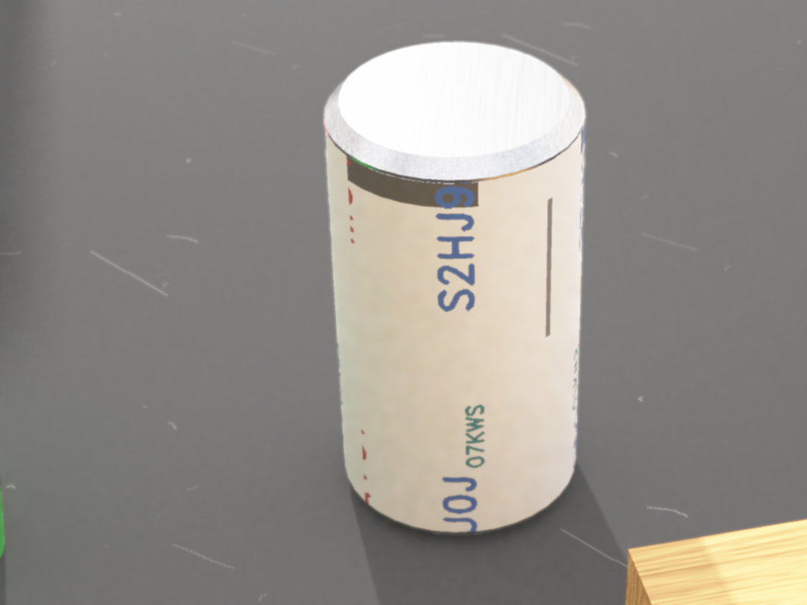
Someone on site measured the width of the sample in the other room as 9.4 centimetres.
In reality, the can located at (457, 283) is 6.4 centimetres wide.
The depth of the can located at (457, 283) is 48.6 centimetres.
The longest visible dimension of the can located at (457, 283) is 13.3 centimetres.
